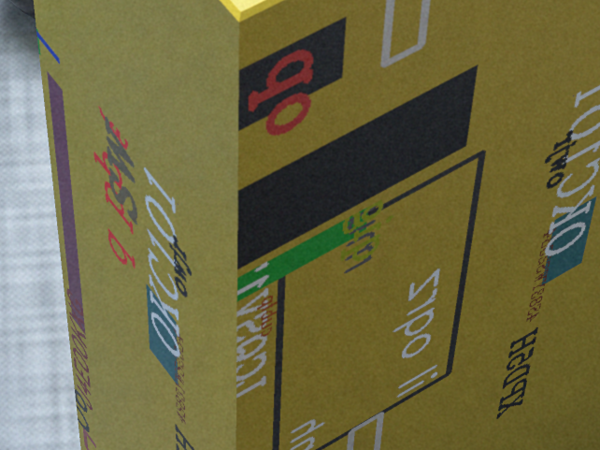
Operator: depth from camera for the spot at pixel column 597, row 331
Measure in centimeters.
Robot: 43.2
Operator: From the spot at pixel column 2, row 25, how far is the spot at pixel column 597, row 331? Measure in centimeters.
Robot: 19.5
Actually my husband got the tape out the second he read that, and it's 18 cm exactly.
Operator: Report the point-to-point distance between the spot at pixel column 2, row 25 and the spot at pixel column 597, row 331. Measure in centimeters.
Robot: 18
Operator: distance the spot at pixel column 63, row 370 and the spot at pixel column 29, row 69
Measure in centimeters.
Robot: 8.3
